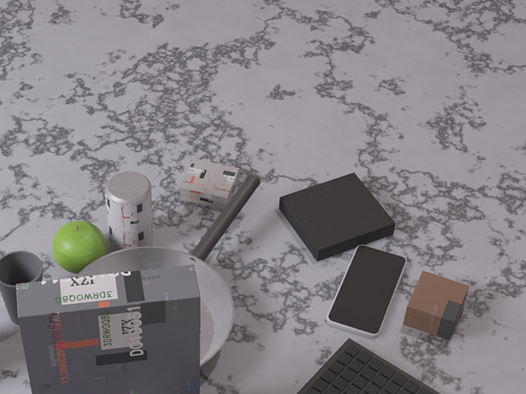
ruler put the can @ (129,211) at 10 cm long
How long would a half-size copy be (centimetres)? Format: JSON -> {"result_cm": 5}
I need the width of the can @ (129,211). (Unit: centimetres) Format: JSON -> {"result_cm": 6}
